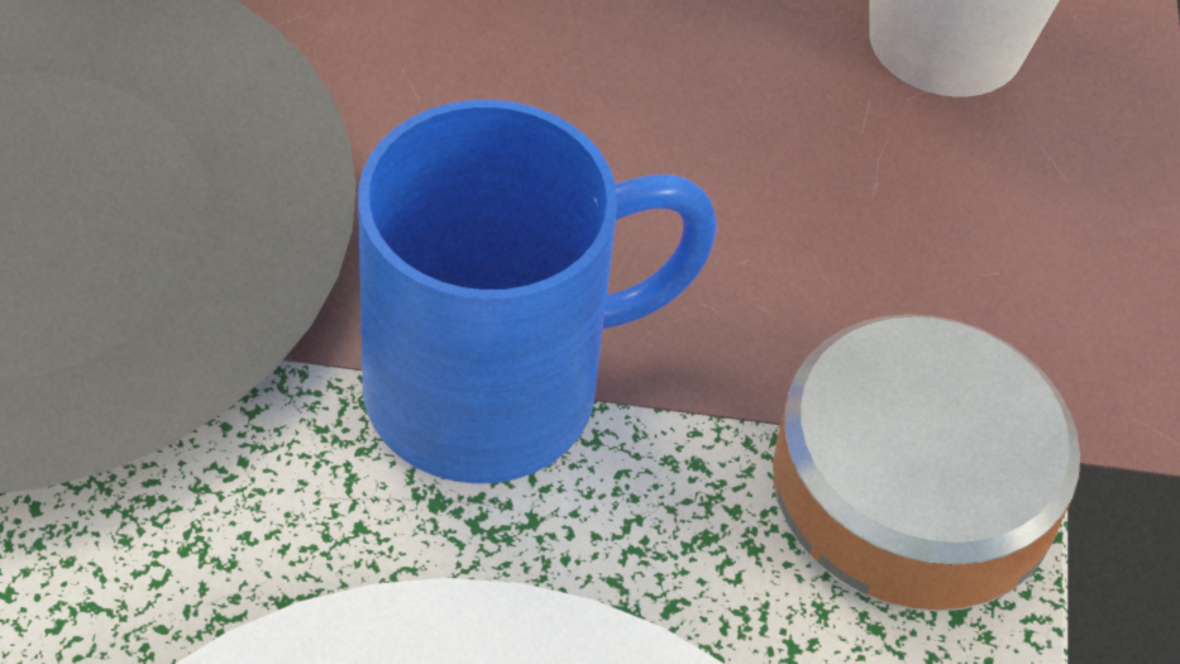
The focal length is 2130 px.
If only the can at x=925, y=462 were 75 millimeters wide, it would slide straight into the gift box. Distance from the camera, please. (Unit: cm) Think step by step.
True size ≈ 8.3 cm
Edge pixels: (780, 427), (1070, 499)
Apparent size = sqrt((1070 - 780)^2 + (499 - 427)^2) = 299 px
Distance from the camera = focal length * true size / apparent size = 2130 * 8.3 / 299 = 59.1 cm
